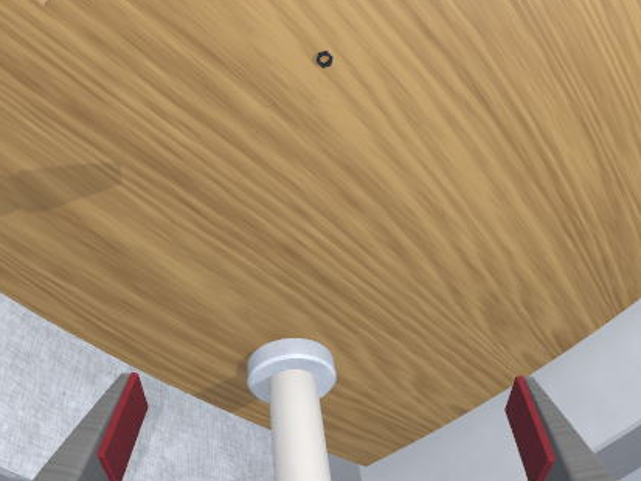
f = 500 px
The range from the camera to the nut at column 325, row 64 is 12.1 inches.
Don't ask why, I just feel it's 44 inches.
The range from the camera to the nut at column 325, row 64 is 12.1 inches.
